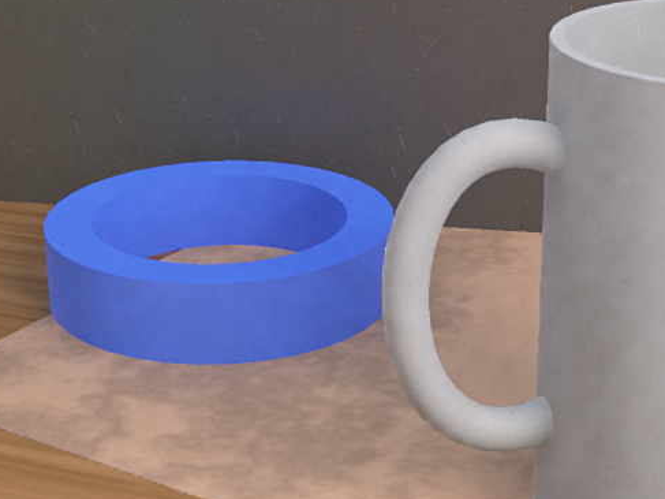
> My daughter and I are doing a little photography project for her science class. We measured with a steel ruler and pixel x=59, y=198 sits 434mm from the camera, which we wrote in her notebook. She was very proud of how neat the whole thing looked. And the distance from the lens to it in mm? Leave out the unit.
434
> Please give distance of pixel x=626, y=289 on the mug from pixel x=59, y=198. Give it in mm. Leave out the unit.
218
